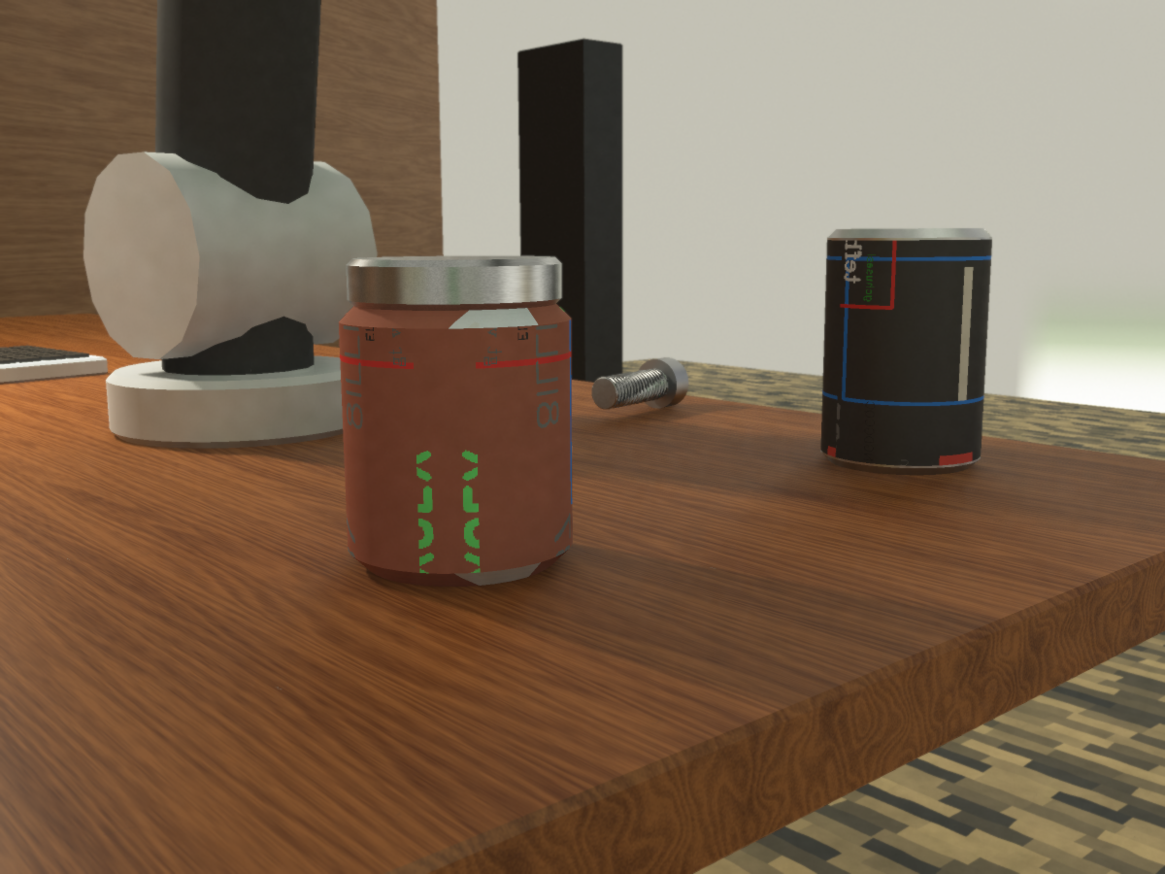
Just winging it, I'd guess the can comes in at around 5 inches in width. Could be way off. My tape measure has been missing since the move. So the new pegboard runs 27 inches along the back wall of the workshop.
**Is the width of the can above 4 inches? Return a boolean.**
false

